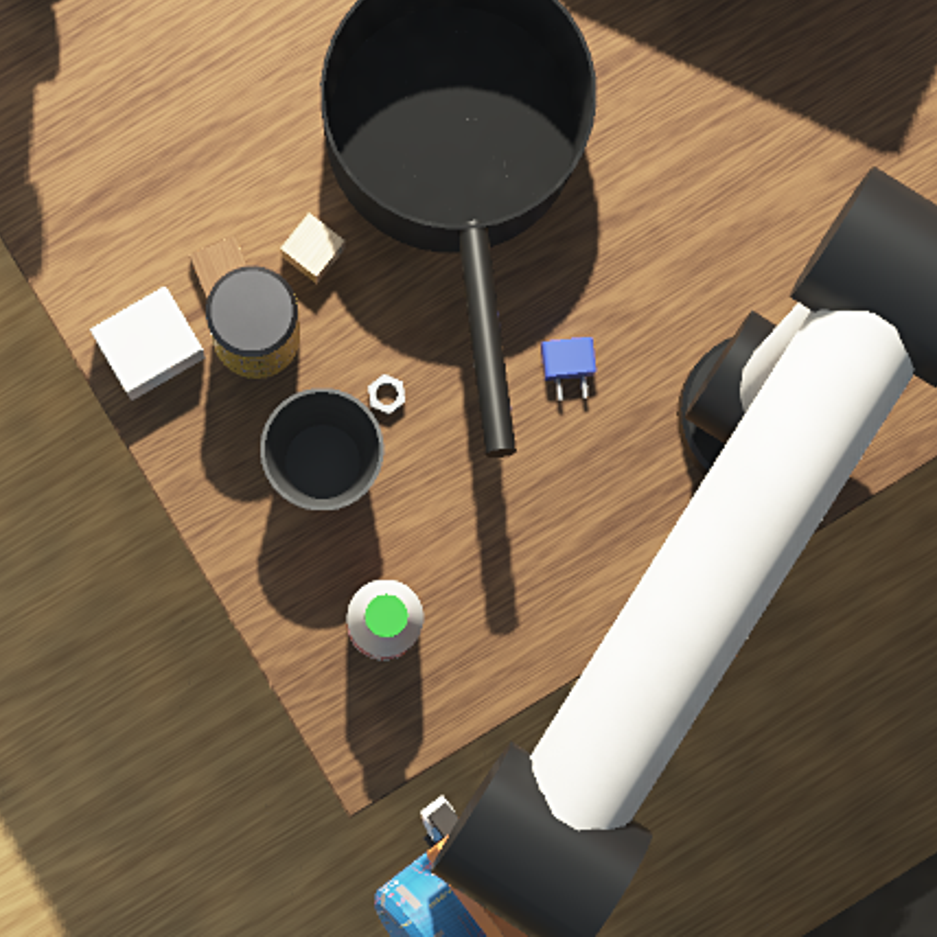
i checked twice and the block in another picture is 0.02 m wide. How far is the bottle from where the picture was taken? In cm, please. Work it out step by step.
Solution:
True size: about 5.3 cm
Opposite edges: (346, 619), (421, 619)
Size in pixels = 421 - 346 = 75 px
Focal length: about 2760 px
Depth = focal length * true size / size in pixels = 2760 * 5.3 / 75 = 195.0 cm
